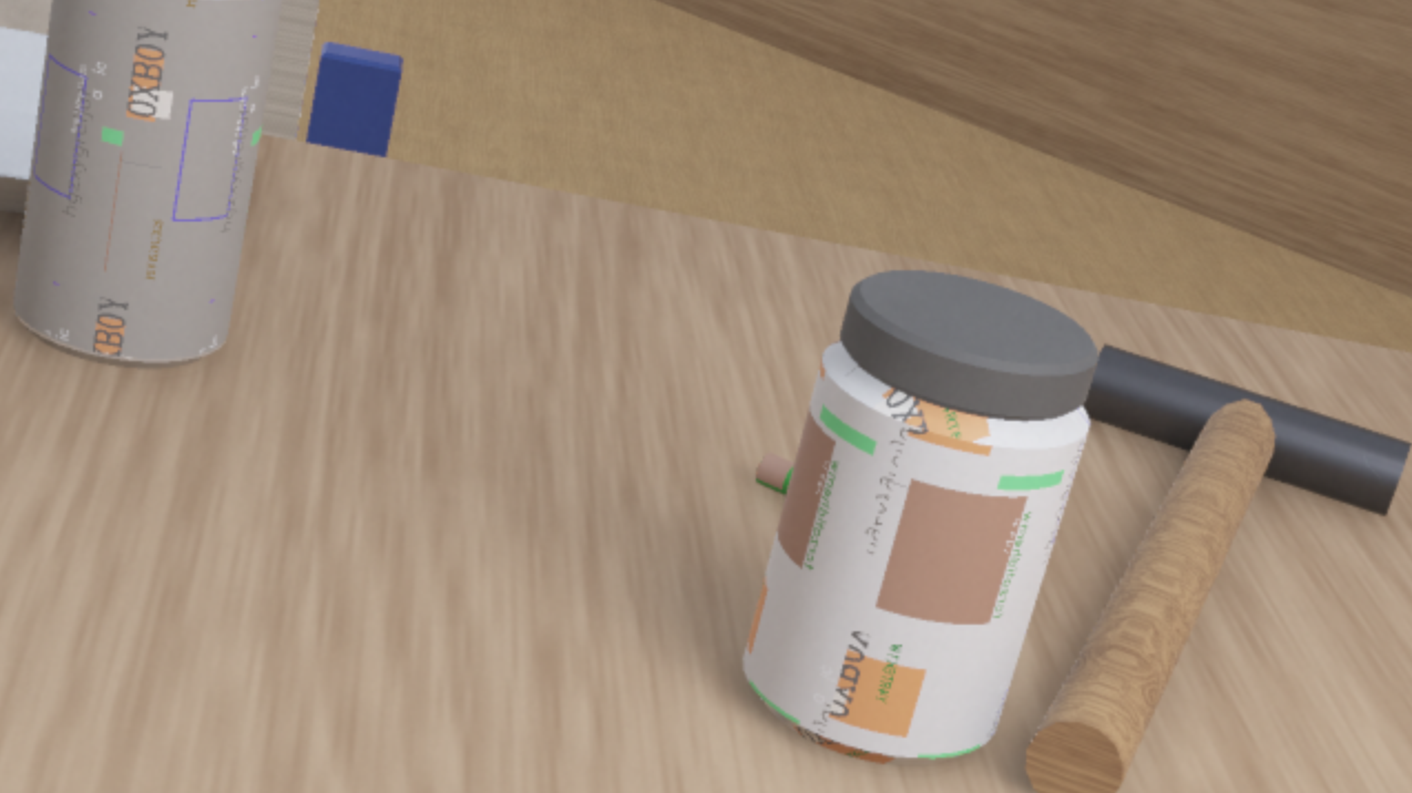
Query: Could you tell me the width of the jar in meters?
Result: It's about 0.067m across.
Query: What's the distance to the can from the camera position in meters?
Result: 0.771m from the camera.
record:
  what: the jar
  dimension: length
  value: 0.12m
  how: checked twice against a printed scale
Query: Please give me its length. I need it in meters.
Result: Using the given value, 0.12m.
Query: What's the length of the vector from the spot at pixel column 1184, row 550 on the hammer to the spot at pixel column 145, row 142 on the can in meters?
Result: I get 0.314m.
